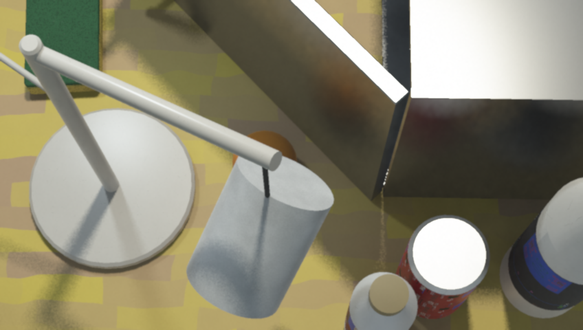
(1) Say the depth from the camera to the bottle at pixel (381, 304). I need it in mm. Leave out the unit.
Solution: 775
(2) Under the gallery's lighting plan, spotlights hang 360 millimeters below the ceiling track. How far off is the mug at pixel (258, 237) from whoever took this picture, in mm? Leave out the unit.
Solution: 672
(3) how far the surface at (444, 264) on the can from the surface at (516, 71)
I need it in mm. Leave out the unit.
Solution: 175
